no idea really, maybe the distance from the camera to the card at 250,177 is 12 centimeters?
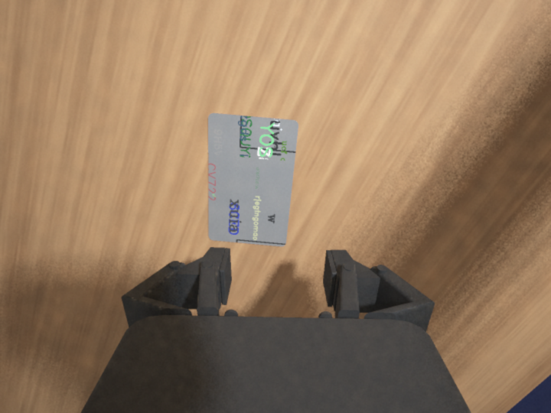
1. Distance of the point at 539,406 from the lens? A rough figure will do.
The camera is separated from the point at 539,406 by 148 centimeters.
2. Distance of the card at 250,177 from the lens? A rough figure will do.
The camera depth at the card at 250,177 is 20 centimeters.
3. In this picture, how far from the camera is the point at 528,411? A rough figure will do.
The camera is separated from the point at 528,411 by 149 centimeters.
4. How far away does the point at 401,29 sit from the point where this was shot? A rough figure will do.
The depth of the point at 401,29 is 17 centimeters.
